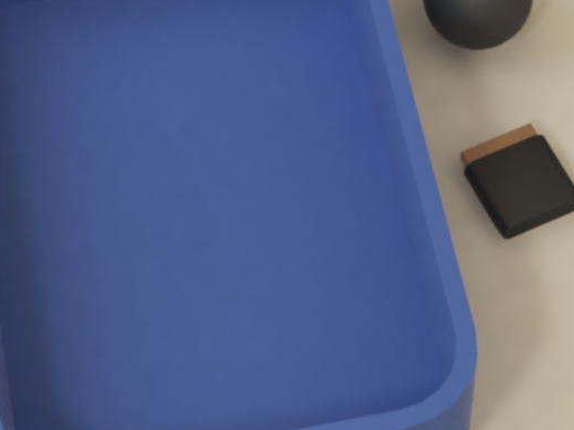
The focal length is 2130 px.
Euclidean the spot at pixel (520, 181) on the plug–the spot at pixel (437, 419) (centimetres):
13.1
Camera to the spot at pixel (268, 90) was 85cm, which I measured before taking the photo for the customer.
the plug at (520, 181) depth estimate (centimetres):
81.7
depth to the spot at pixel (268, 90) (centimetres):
85
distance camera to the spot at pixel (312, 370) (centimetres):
78.7
